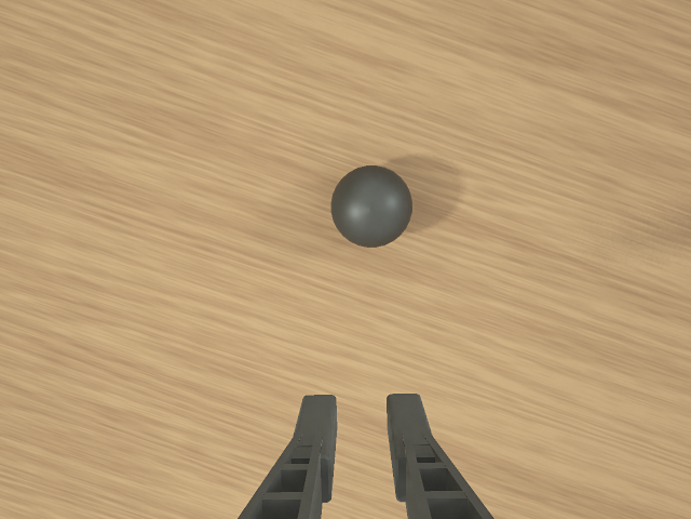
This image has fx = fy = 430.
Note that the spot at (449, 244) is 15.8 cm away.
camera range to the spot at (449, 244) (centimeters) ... 15.8
